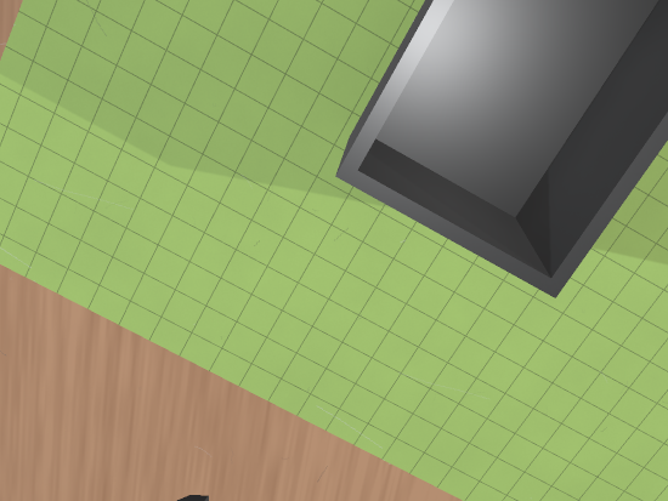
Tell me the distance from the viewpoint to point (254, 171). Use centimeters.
34
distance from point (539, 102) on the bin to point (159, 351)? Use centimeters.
22.2
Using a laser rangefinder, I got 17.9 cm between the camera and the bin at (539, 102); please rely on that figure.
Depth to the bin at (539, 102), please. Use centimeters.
17.9
